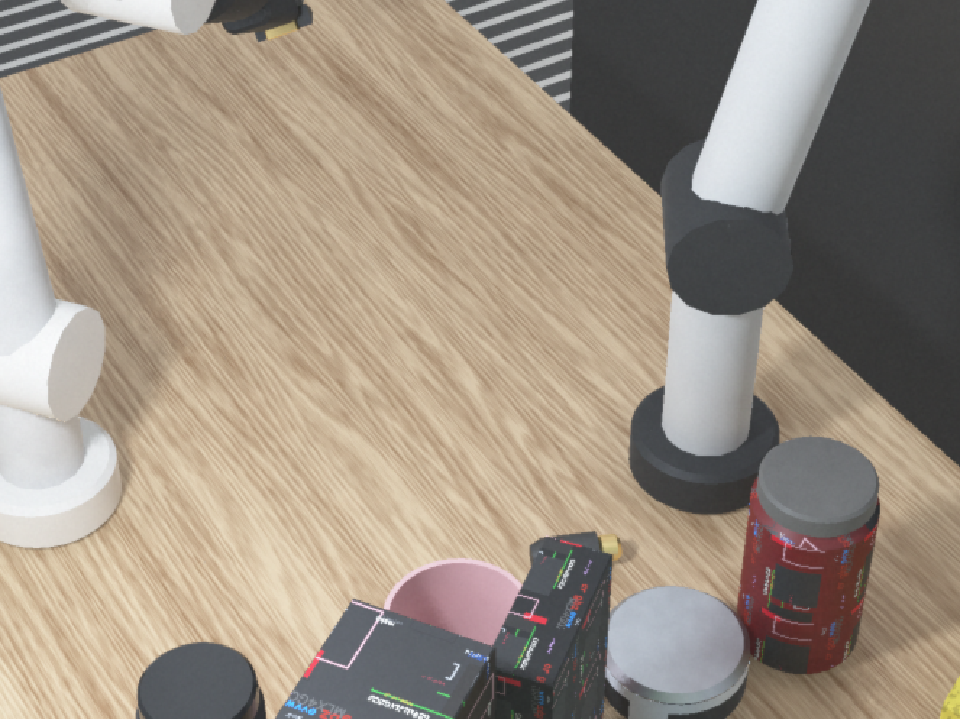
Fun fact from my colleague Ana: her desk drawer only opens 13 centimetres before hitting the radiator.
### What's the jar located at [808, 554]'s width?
Looks like 7 centimetres.

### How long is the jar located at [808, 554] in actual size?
Probably 14.1 centimetres.

